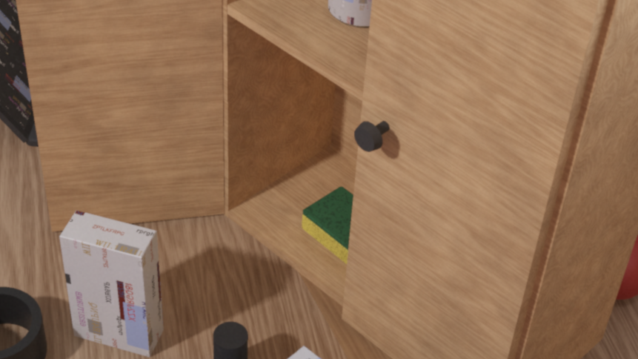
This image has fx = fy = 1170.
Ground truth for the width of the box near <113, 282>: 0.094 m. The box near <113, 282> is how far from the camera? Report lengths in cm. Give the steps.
True size ≈ 9.4 cm (as stated)
Endpoints: (67, 286), (159, 280)
Apparent size = √((159 − 67)² + (286 − 280)²) = 92 px
Depth = focal length × true size ÷ apparent size = 1170 × 9.4 ÷ 92 = 119.5 cm
